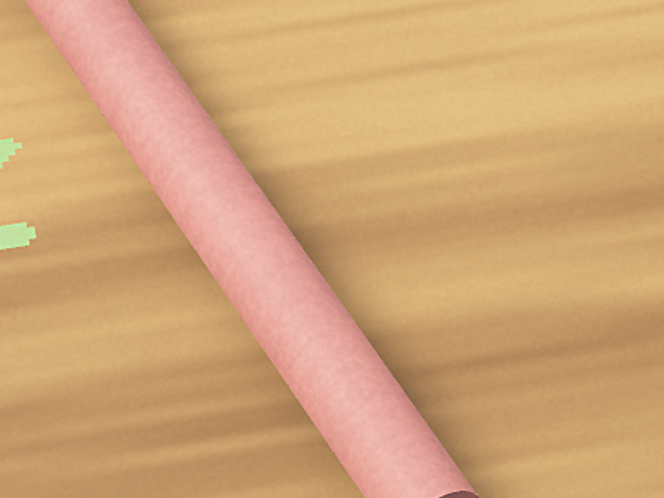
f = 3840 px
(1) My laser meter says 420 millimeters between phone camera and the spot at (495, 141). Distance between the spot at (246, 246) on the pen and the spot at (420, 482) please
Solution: Approximately 36 millimeters.
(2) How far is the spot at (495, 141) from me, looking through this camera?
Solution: 420 millimeters.
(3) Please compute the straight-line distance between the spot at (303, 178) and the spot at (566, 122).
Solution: Approximately 30 millimeters.
